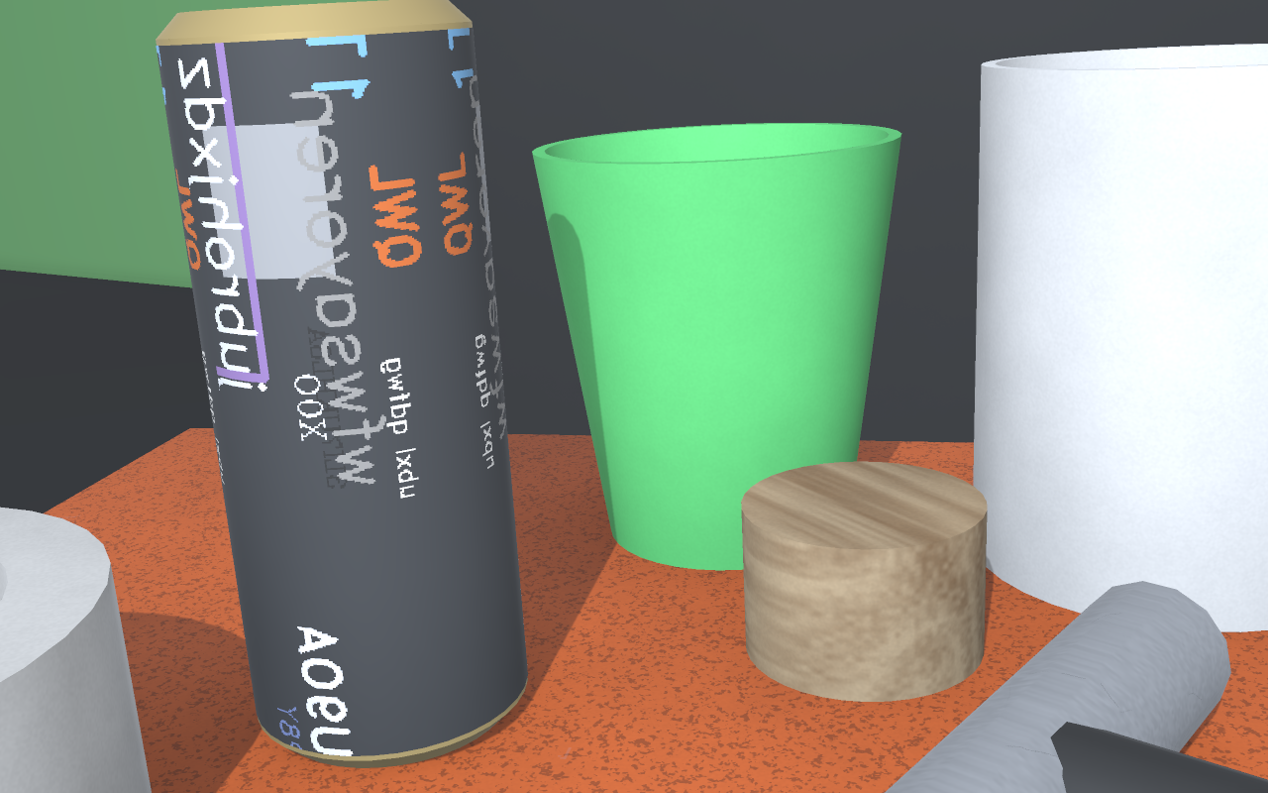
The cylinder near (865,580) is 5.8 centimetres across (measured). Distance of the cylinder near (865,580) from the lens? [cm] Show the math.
Physical span = 5.8 cm, as given
Edge pixels: (744, 581), (985, 581)
Span in pixels = 985 - 744 = 241 px
Focal length: about 1320 px
Depth = focal length * physical span / span in pixels = 1320 * 5.8 / 241 = 31.8 cm
